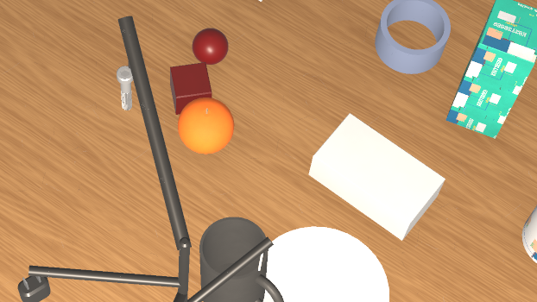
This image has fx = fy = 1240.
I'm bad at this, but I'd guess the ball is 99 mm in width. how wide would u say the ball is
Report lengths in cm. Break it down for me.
Distance ≈ 161.8 cm
Edge pixels: (192, 46), (228, 46)
Size in pixels = 228 - 192 = 36 px
Physical size = distance · size in pixels / focal length = 161.8 · 36 / 1240 = 4.7 cm
